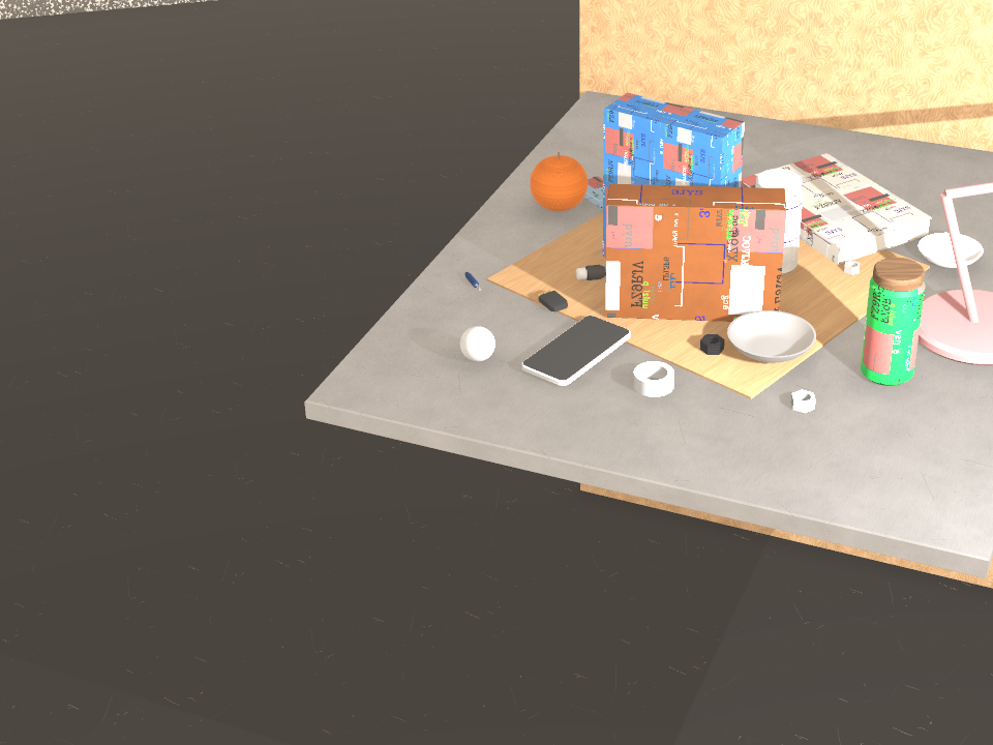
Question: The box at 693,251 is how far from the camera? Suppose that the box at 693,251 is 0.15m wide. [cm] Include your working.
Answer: Real size ≈ 15.0 cm (your figure)
Opposite edges: (606, 251), (782, 255)
Size in pixels = √((782 - 606)² + (255 - 251)²) = 176 px
Focal length ≈ 1690 px
Depth = focal length · real size / size in pixels = 1690 · 15.0 / 176 = 144.0 cm
